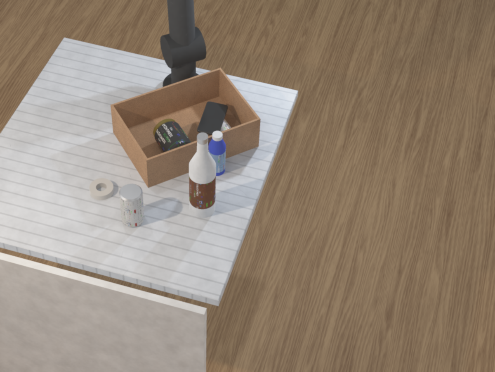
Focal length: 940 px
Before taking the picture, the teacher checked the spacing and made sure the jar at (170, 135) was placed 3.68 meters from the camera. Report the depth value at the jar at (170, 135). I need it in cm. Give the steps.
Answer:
Distance from the camera ≈ 368.0 cm (given)
No estimate is needed, so the answer is 368.0 cm.
